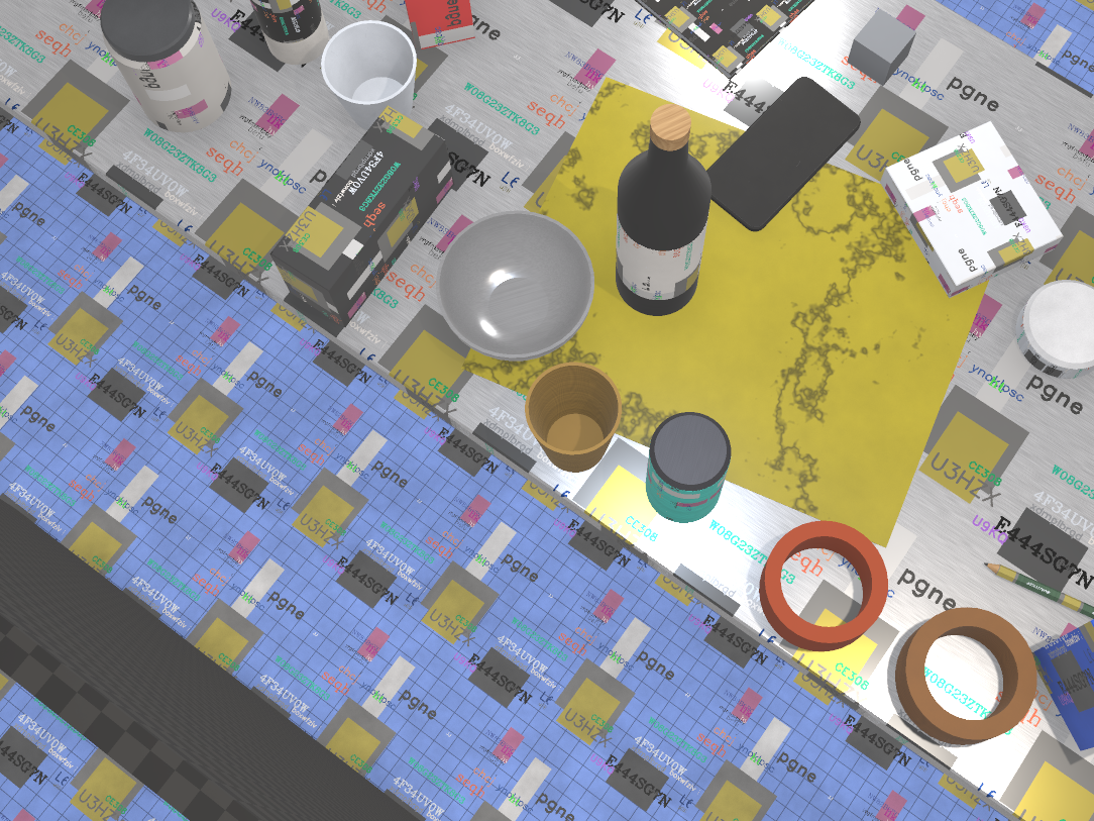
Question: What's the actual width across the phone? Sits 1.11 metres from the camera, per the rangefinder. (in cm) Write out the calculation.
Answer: Distance from the camera = 111.0 cm (your figure)
Endpoints: (751, 124), (808, 180)
Apparent size = sqrt((808 - 751)**2 + (180 - 124)**2) = 80 px
Focal length ~ 1520 px
True size = distance from the camera * apparent size / focal length = 111.0 * 80 / 1520 = 5.8 cm
